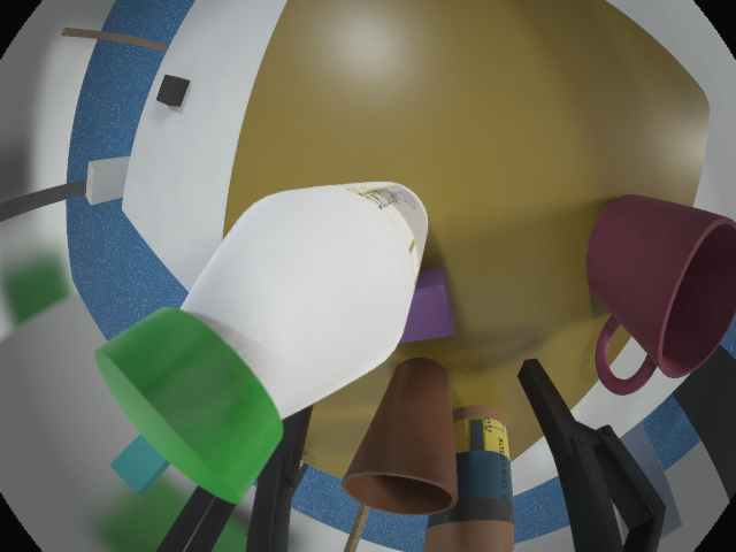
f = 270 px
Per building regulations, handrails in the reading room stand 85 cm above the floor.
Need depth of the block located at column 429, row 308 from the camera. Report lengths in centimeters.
14.6 cm
